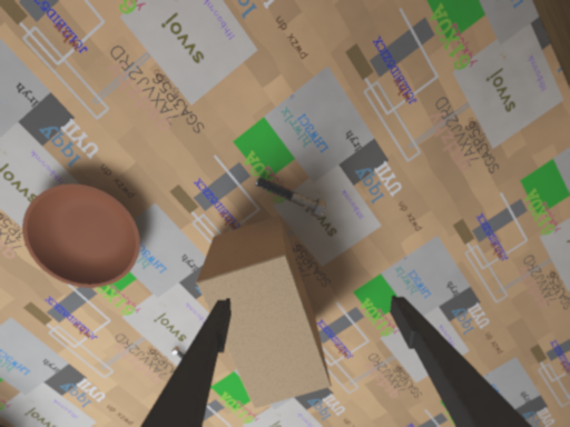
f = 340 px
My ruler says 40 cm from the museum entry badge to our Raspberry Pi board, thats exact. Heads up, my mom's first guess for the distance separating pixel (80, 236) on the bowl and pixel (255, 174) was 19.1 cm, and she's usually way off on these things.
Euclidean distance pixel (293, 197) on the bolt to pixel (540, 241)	21.4 cm
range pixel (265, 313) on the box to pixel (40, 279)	19.2 cm
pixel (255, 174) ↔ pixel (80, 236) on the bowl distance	14 cm
